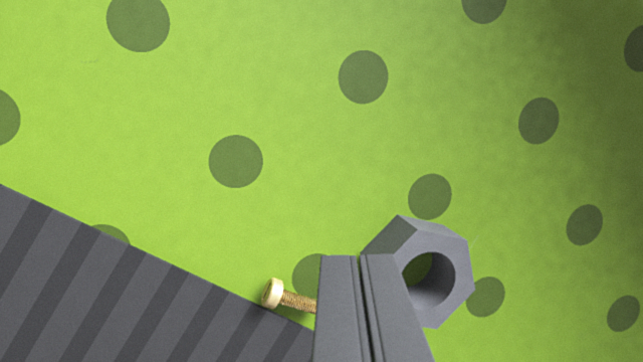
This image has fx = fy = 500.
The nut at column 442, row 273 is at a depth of 20.9 cm.
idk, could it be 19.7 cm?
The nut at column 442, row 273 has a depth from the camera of 20.9 cm.
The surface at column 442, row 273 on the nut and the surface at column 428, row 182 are 3.8 cm apart.
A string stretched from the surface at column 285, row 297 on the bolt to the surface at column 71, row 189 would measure 8.7 cm.
